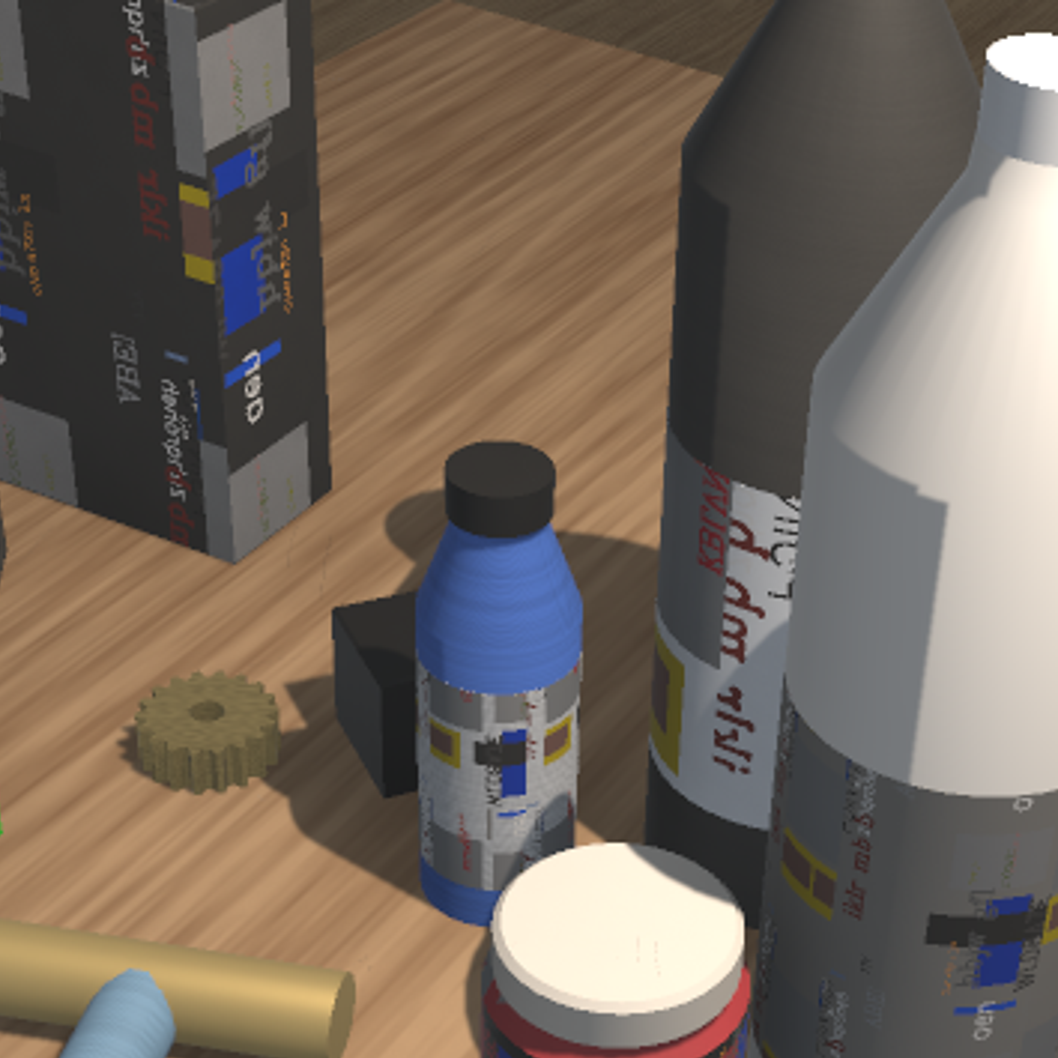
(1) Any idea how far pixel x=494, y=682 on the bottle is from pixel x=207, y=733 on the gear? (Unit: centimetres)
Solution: Roughly 13.9 centimeters.
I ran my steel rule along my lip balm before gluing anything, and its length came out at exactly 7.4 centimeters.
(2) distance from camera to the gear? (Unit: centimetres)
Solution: Estimated at 75 centimeters.
